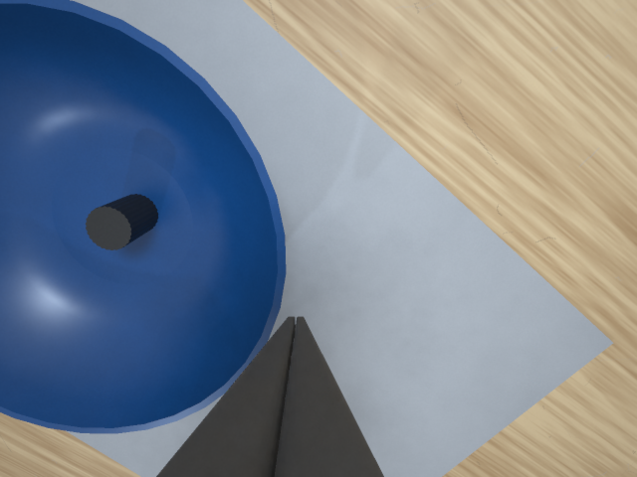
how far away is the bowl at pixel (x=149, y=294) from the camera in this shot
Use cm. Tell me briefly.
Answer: About 18.8 centimetres from the camera.
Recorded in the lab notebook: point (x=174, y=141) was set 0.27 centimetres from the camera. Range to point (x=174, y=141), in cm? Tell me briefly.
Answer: I think there's been a mix-up: it looks like 16.2 centimetres, not 0.27 centimetres.
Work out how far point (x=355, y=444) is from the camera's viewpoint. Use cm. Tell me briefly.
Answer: It's about 7.6 centimetres away.
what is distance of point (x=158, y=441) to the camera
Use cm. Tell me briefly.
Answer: The camera is 22.2 centimetres from point (x=158, y=441).
